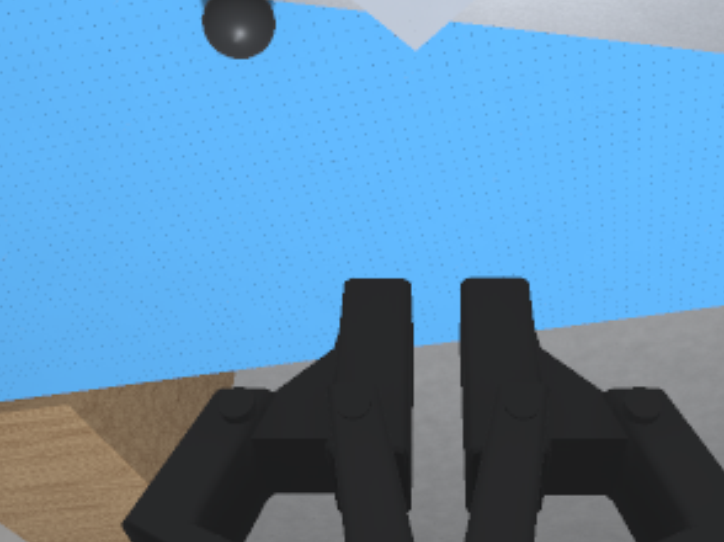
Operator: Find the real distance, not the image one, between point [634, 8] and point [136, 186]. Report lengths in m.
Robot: Approx. 0.35 meters.
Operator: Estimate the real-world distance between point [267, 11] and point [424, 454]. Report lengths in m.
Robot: Approx. 2.433 meters.
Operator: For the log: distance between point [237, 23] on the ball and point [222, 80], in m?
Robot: Approx. 0.078 meters.
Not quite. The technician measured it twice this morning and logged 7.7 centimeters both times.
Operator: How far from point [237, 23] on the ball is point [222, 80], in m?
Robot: 0.077 meters.
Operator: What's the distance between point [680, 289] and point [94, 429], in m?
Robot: Approx. 1.048 meters.
